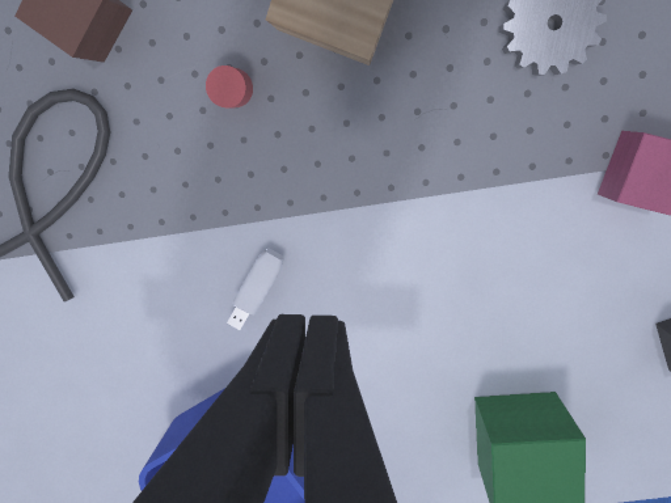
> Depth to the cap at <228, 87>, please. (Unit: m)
0.242
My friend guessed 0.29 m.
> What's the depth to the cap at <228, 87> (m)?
0.242
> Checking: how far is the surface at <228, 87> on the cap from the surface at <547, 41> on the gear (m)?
0.144
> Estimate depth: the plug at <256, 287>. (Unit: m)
0.275
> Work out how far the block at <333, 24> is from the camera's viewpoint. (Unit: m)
0.217
